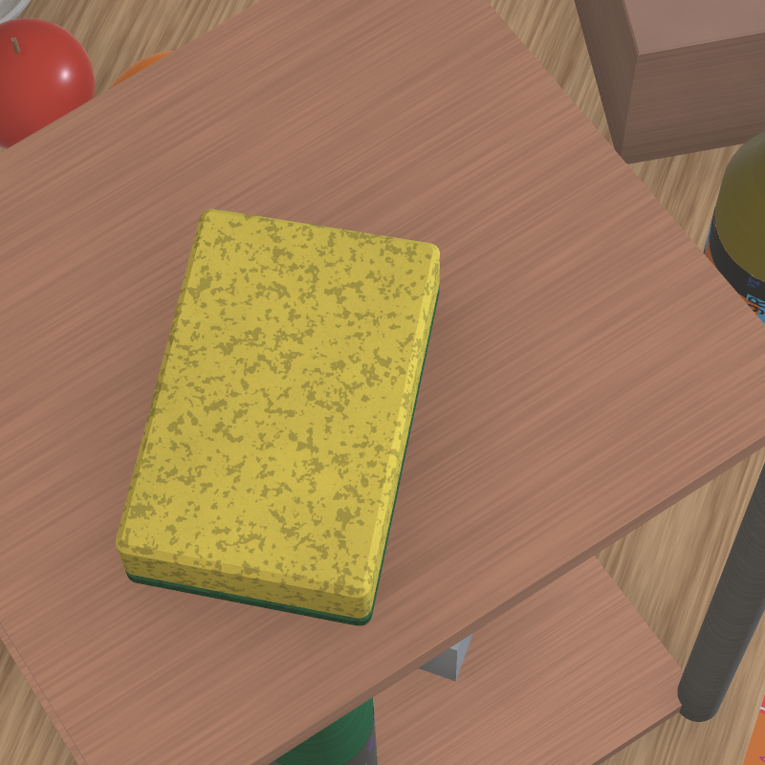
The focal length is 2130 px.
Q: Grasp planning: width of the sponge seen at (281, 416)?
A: ~7.3 centimeters
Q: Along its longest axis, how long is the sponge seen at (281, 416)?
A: ~11.2 centimeters
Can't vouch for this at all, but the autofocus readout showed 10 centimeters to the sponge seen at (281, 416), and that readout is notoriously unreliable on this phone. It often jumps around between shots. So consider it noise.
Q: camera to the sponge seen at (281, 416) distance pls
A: ~59.7 centimeters
